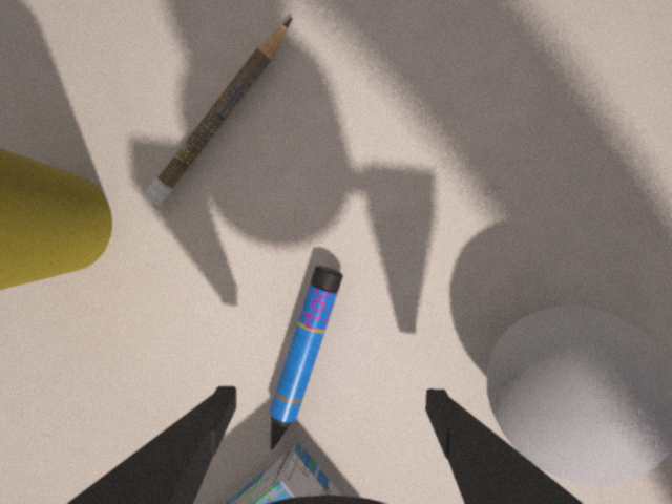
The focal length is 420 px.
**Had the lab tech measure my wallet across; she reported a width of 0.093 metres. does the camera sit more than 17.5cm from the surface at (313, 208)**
yes

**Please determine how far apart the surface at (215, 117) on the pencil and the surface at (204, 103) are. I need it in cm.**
1.7cm

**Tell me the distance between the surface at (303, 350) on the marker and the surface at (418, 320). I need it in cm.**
5.9cm

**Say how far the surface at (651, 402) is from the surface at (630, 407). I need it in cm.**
0.8cm

